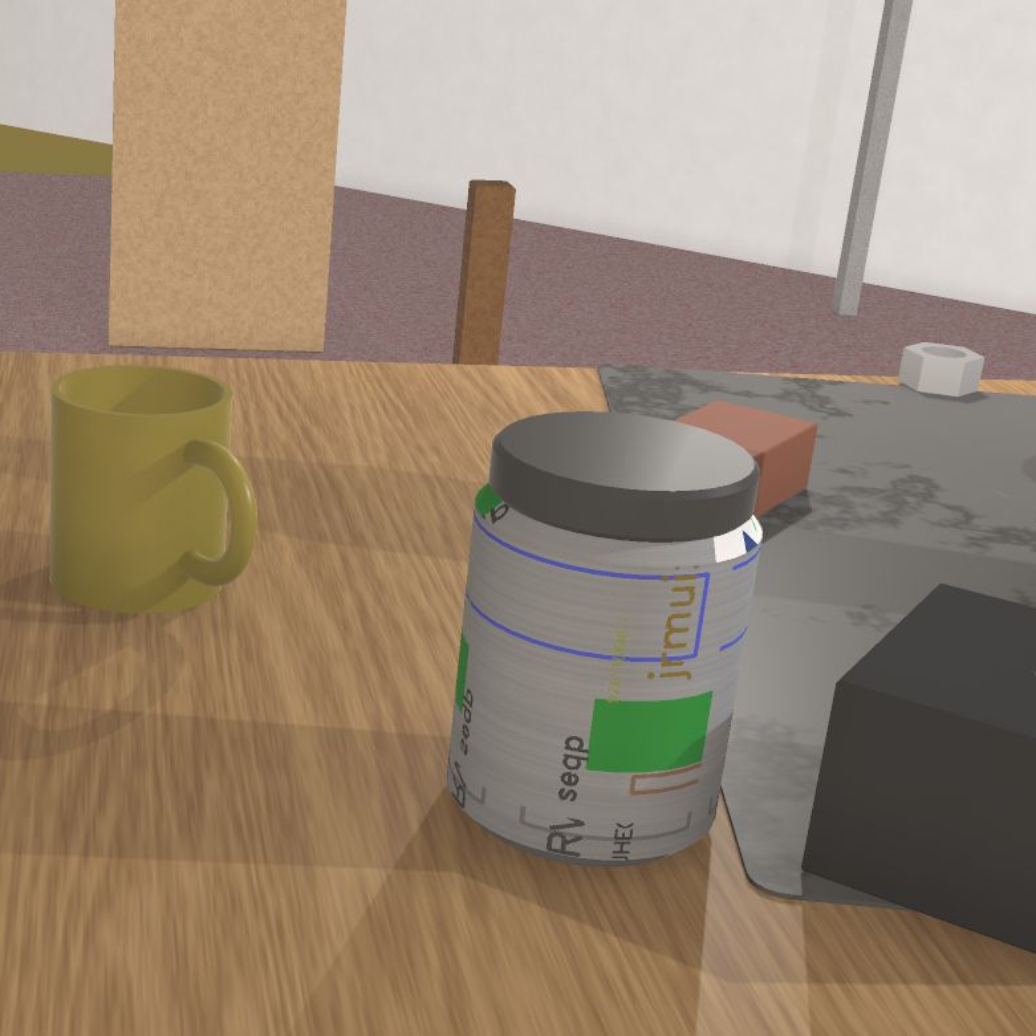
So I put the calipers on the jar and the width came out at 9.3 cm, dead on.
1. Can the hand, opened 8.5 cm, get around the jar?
no
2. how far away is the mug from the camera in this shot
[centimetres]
The depth is 77.4 cm.
